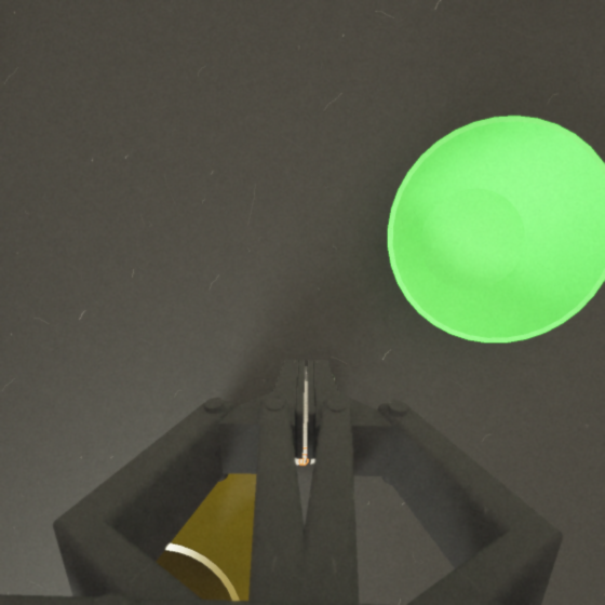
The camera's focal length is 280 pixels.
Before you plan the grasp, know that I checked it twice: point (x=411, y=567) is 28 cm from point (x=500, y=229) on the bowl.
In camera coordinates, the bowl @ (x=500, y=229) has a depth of 20.1 cm.
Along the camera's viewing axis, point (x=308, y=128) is 20.7 cm out.
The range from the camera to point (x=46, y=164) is 22.3 cm.
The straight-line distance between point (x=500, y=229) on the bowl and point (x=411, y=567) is 28 cm.
